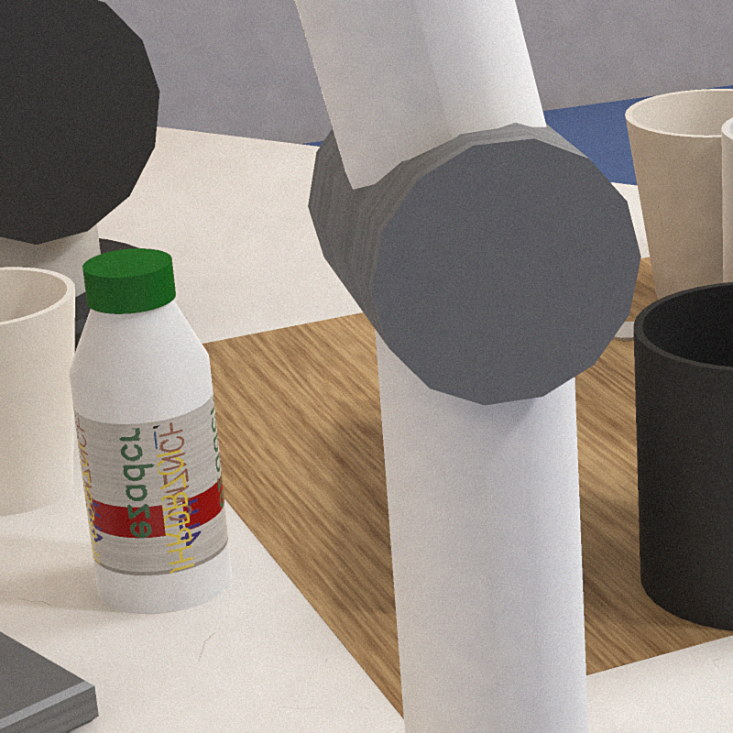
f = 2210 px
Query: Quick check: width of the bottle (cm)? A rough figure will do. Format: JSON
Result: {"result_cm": 5}
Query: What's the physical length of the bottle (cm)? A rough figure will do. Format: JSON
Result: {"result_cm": 13}
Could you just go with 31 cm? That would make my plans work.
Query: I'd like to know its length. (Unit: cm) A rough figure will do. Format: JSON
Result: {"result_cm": 13}
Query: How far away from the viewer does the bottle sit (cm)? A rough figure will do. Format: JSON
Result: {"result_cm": 75}
